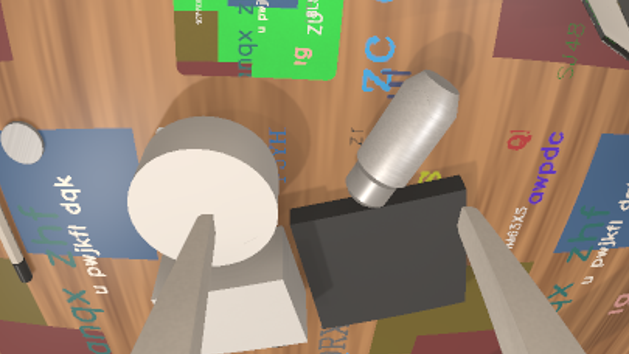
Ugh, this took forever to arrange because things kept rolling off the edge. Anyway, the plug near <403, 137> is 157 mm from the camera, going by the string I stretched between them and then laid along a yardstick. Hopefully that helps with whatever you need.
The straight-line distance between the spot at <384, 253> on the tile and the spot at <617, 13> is 129 mm.
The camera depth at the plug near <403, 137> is 157 mm.
